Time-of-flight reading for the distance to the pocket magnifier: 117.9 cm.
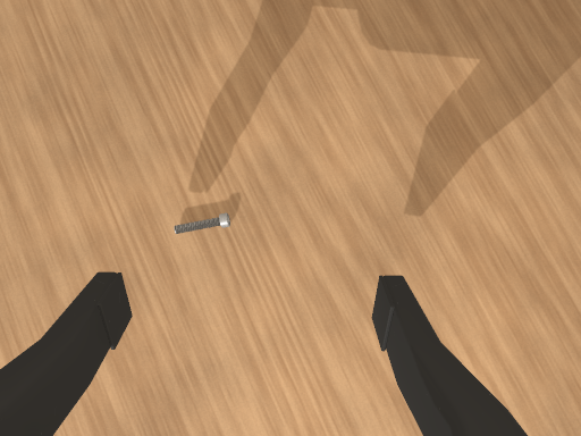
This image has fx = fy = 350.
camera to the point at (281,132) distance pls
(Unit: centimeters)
16.3 cm
